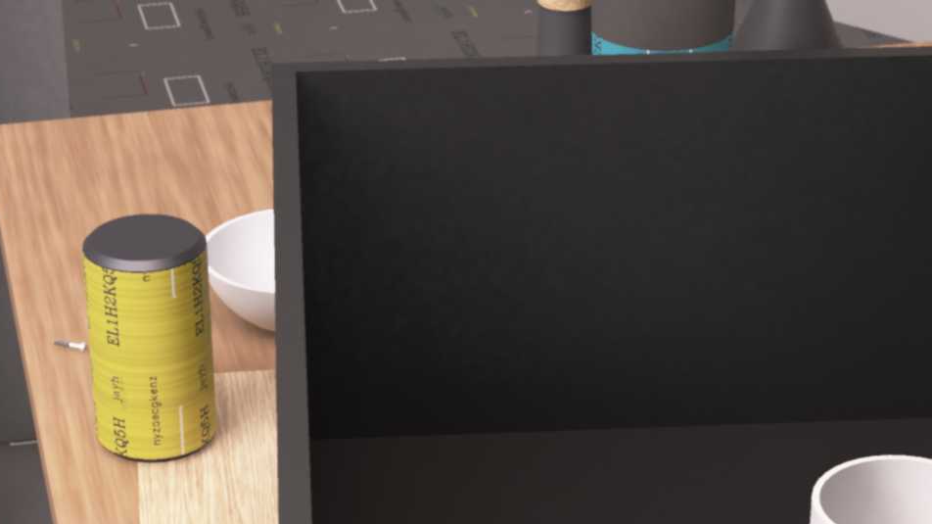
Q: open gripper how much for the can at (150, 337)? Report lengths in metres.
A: approximately 0.06 m
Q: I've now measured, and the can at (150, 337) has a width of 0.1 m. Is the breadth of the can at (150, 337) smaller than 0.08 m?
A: nope
